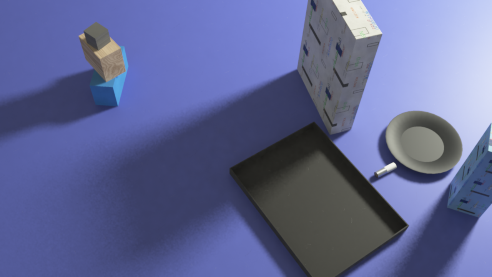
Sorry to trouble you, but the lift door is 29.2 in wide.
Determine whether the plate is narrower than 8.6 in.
Yes.
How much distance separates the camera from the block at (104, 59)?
Approximately 44.8 in.
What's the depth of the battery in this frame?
Approximately 45 in.
